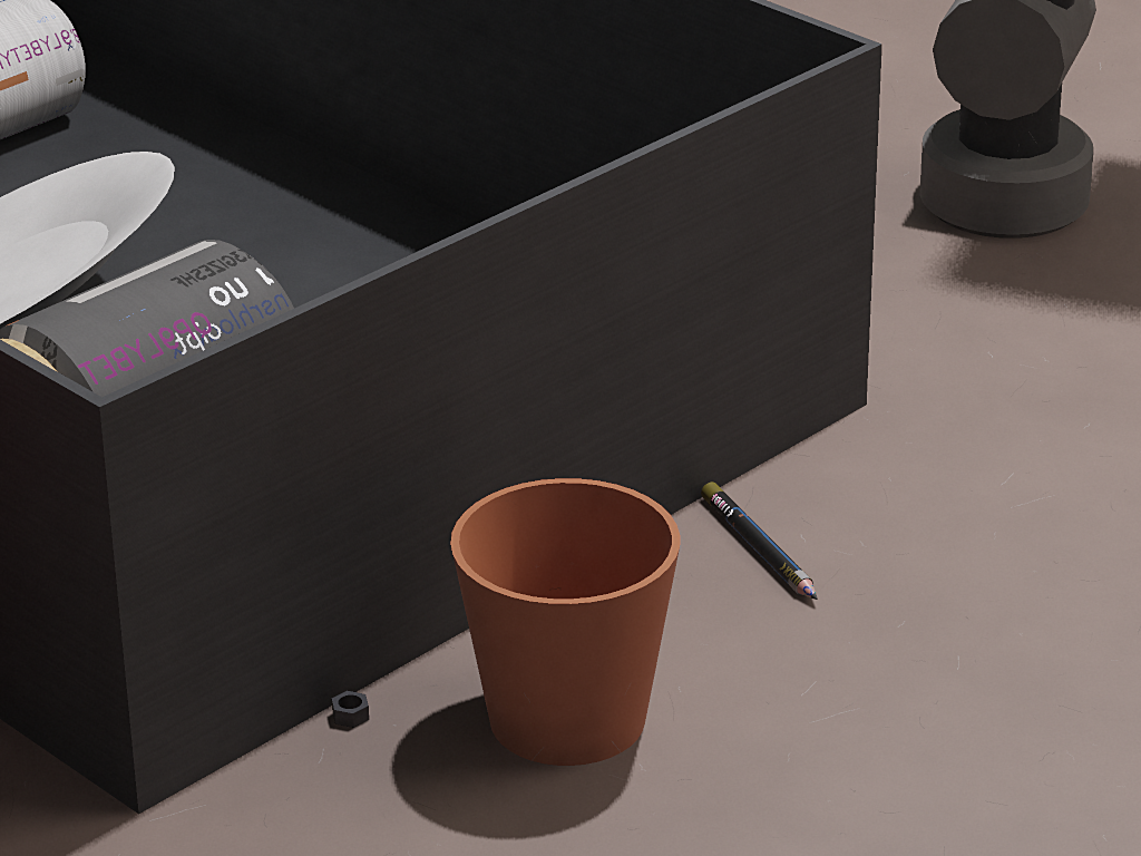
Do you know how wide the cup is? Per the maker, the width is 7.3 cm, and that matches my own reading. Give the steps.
True span = 7.3 cm (your figure)
No estimate is needed, so the answer is 7.3 cm.
